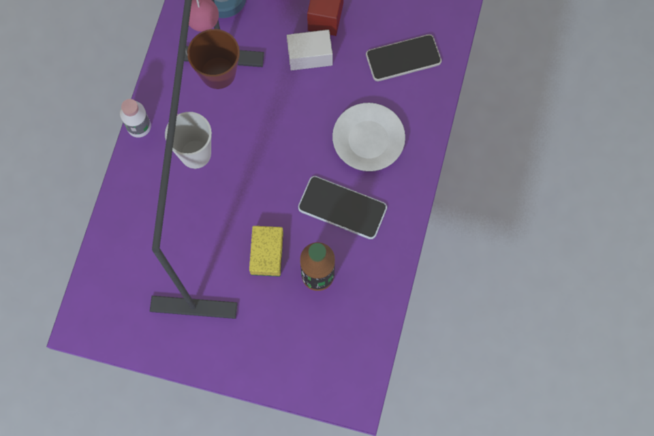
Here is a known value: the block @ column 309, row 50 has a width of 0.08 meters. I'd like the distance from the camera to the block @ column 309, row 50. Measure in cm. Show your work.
Physical size = 8.0 cm (given)
Edge pixels: (288, 52), (331, 47)
Size in pixels = √((331 − 288)² + (52 − 47)²) = 43 px
Focal length ≈ 1010 px
Distance = focal length × physical size ÷ size in pixels = 1010 × 8.0 ÷ 43 = 187.9 cm
